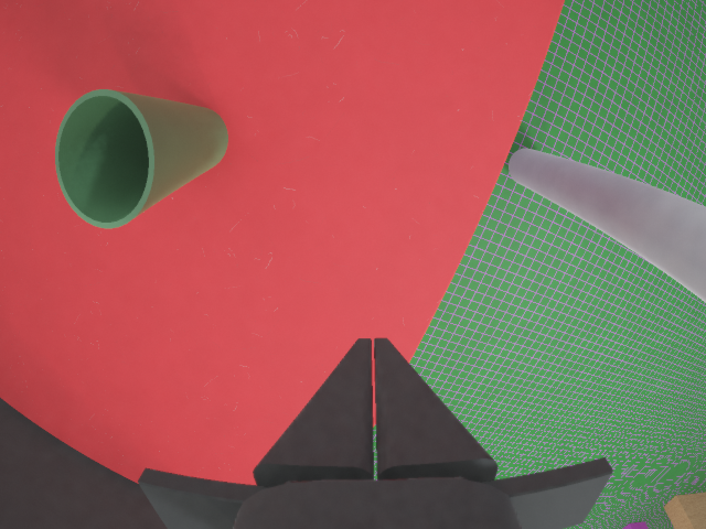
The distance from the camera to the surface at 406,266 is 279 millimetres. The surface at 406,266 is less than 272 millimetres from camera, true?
no

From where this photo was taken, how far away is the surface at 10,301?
335 millimetres

